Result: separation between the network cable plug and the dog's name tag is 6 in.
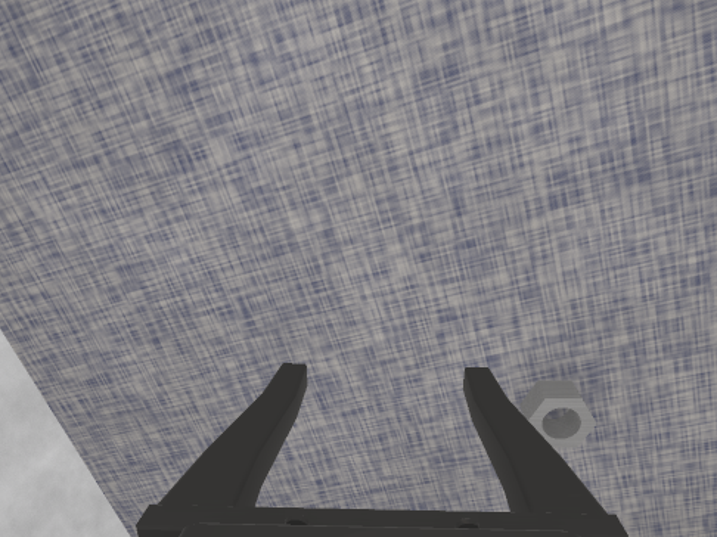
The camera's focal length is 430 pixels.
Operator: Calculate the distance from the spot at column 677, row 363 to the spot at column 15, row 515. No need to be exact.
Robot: Just about 23 in.
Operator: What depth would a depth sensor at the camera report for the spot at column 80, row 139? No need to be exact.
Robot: That's 7 in.
